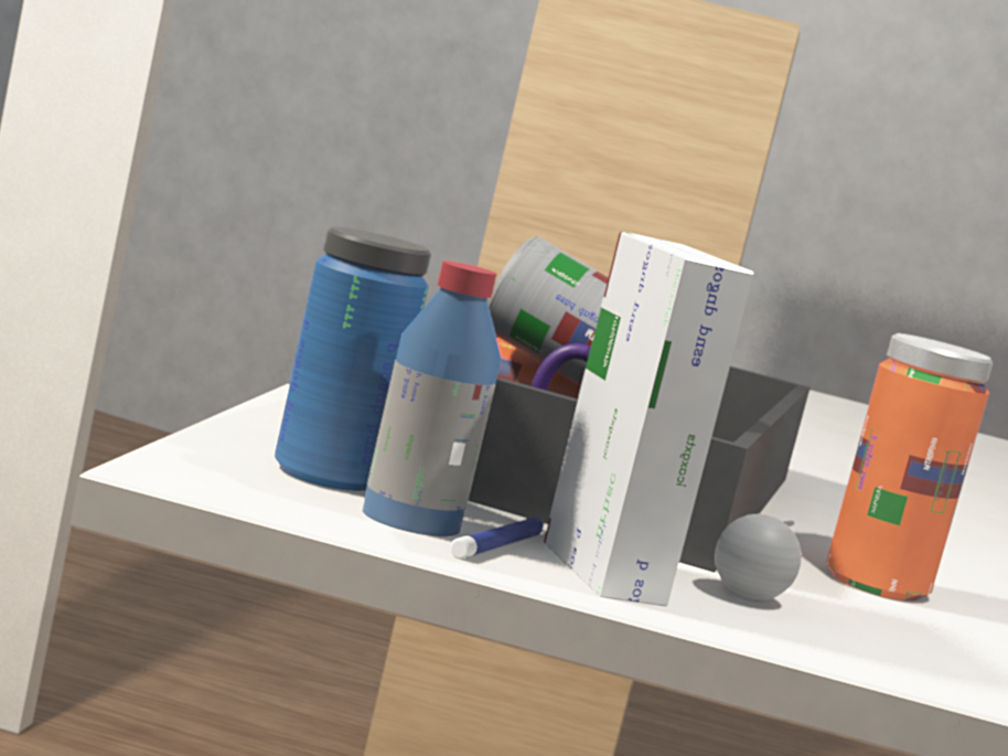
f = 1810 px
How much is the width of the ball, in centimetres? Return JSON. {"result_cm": 4.7}
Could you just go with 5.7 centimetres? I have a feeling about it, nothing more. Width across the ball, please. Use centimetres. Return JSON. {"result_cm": 4.7}
